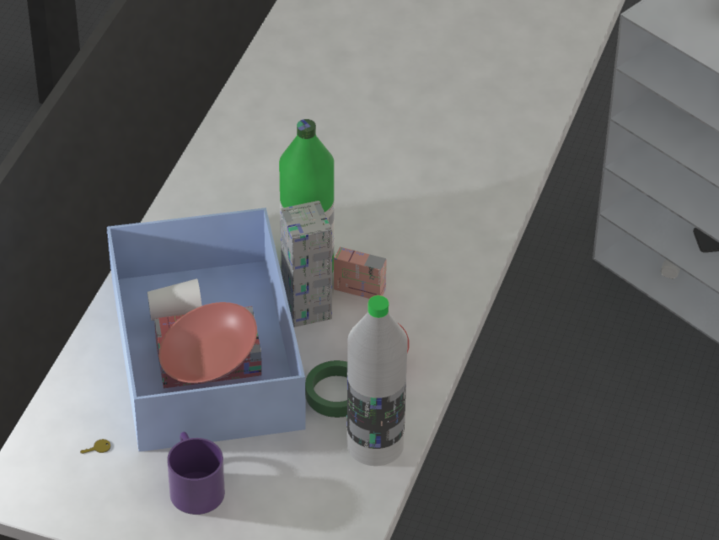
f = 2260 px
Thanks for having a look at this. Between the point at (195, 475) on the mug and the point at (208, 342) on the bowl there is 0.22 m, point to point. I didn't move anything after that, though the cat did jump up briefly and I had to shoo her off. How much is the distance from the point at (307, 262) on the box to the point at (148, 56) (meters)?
around 0.81 m
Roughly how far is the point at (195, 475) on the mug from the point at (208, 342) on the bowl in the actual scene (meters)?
0.22 m
